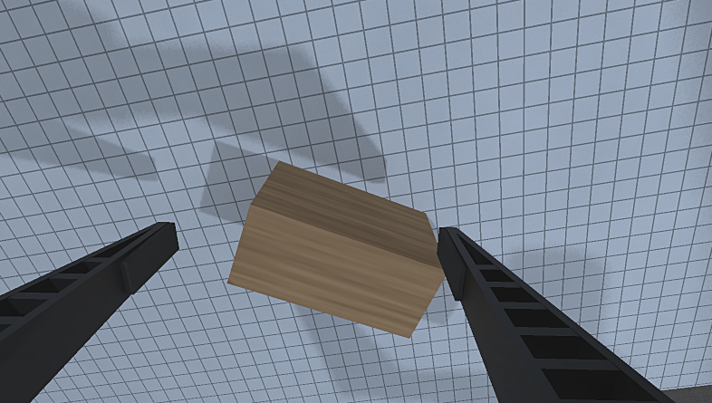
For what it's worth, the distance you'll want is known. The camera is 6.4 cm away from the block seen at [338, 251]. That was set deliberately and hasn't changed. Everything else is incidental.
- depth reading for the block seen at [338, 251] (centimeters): 6.4
